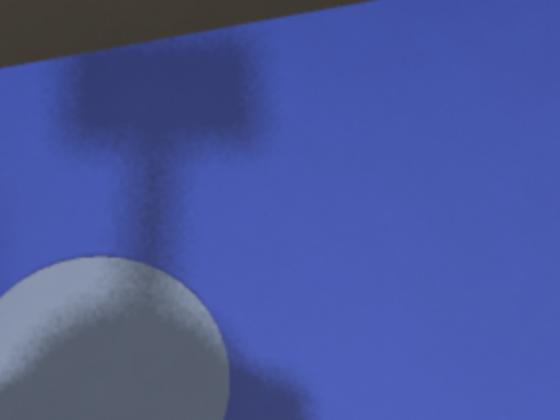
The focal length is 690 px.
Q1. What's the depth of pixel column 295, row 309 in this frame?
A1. 25.8 cm

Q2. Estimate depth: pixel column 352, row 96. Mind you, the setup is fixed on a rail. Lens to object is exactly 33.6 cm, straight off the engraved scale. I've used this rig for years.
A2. 33.6 cm

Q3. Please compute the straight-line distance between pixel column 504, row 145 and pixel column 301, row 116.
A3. 9.4 cm

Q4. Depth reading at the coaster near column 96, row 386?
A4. 23 cm

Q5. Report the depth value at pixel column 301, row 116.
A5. 32.3 cm

